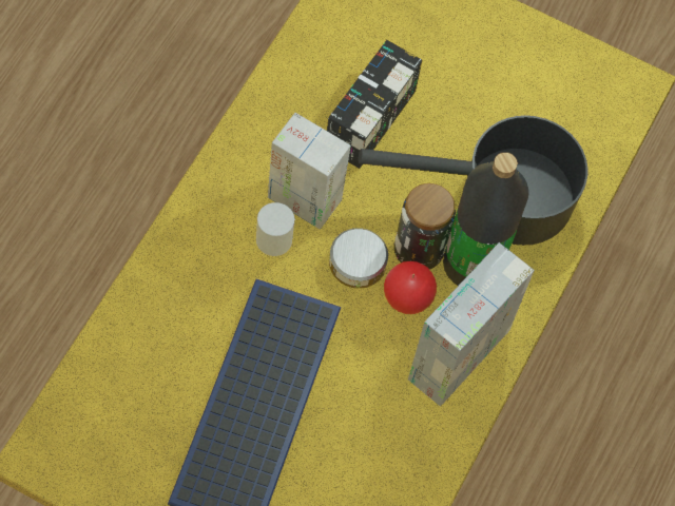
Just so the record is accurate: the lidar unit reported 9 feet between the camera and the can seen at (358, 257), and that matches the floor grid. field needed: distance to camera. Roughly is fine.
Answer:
9 feet
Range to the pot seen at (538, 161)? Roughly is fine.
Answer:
9 feet
